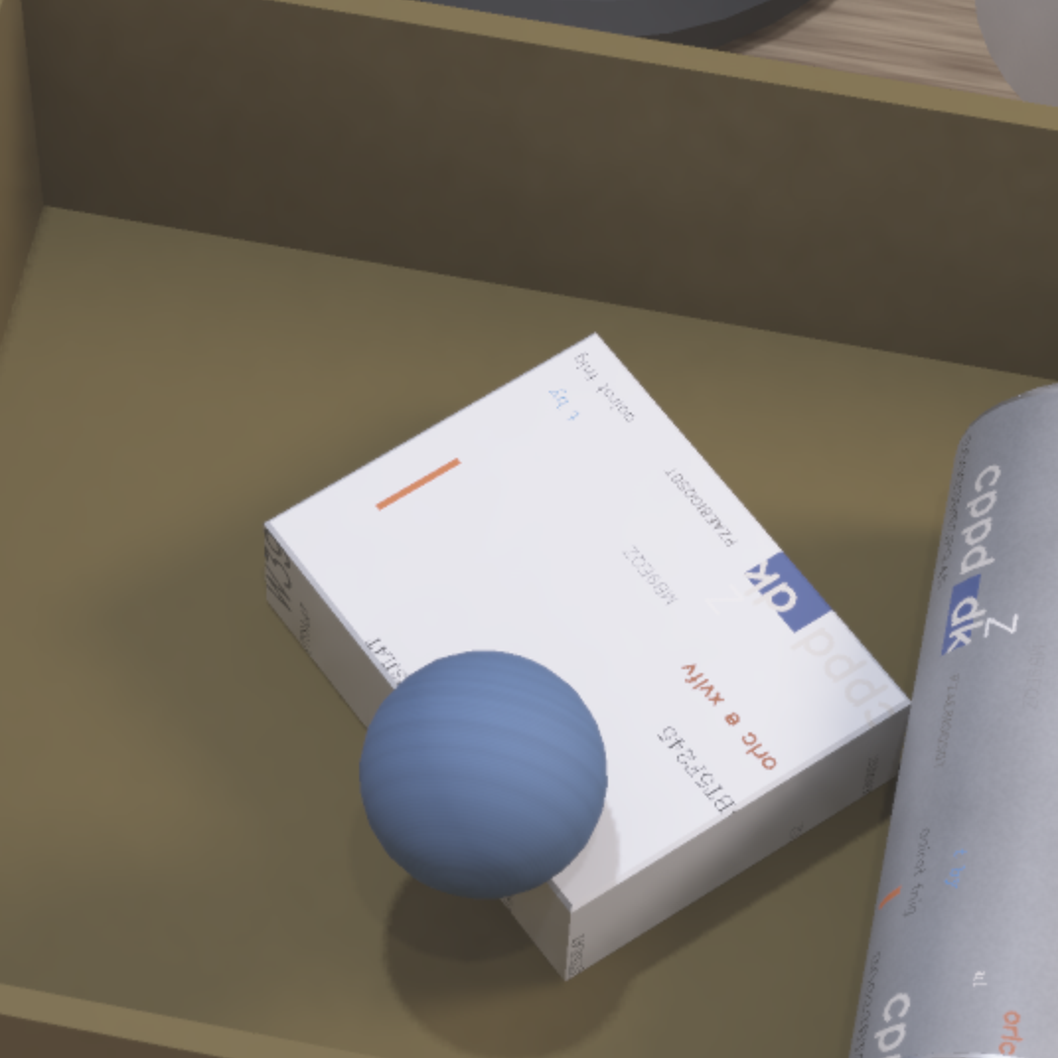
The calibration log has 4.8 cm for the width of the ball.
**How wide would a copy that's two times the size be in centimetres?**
9.6 centimeters

